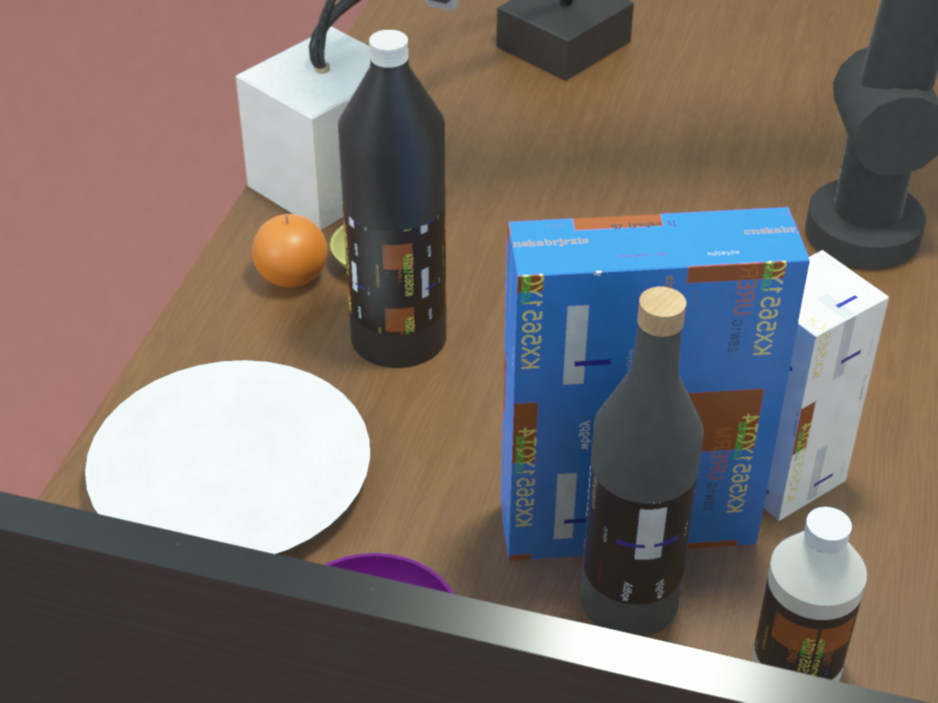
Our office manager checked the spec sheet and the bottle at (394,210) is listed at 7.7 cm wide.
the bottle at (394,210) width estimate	7.7 cm.
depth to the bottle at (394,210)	118.2 cm.
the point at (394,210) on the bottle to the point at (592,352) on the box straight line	24.4 cm.
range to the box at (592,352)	100.7 cm.
